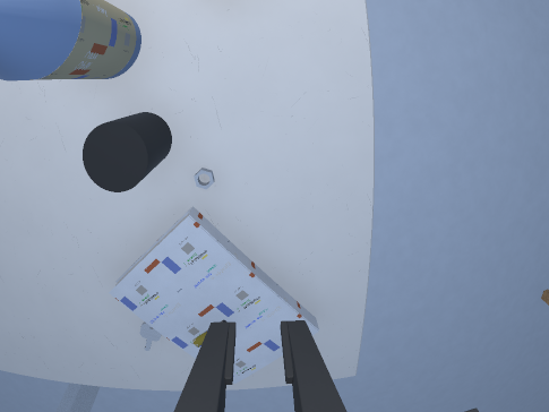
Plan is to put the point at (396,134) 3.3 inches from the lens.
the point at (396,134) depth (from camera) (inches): 37.5
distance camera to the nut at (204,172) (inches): 11.1
